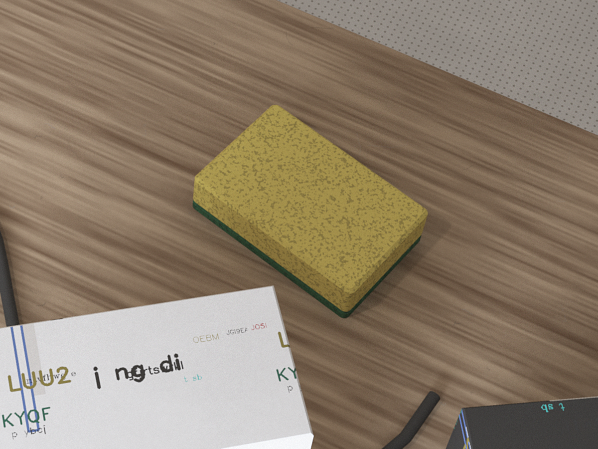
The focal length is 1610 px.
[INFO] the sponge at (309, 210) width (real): 74 mm
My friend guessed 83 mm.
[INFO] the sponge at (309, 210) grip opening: 74 mm
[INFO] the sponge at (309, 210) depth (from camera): 850 mm
